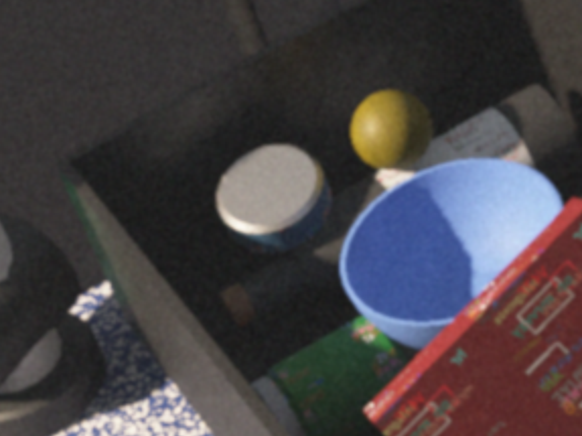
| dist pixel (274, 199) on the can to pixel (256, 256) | 0.14 m |
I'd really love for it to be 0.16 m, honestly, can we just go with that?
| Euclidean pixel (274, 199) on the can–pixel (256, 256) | 0.14 m |
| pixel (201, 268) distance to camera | 2.3 m |
